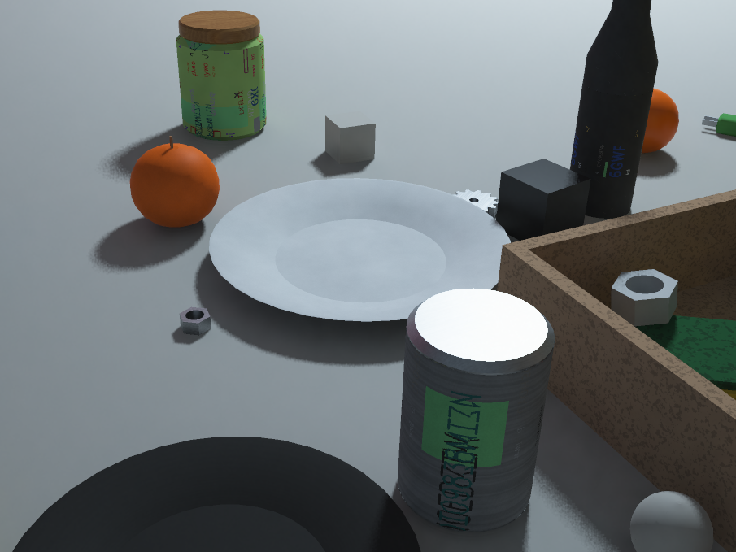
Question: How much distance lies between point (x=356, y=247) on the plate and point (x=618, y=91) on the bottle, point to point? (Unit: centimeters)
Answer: Approximately 25.6 cm.

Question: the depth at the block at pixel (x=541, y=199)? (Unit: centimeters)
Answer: Approximately 72.1 cm.

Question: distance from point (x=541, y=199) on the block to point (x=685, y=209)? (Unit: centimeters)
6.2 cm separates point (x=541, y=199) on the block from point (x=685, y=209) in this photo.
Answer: 6.2 cm.

